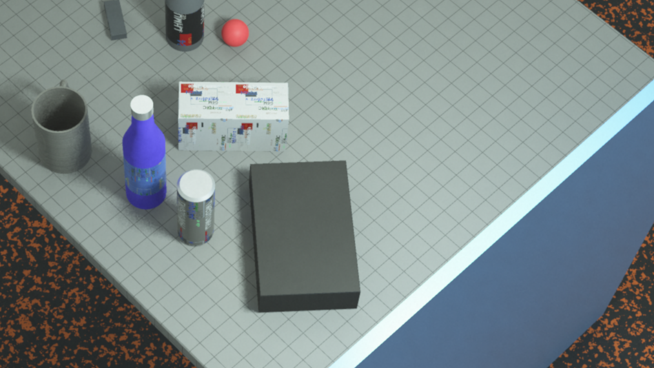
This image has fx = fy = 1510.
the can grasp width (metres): 0.05
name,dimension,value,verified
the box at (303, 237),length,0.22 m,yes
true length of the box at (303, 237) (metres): 0.22
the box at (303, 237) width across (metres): 0.14
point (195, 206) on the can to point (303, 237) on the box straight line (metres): 0.16
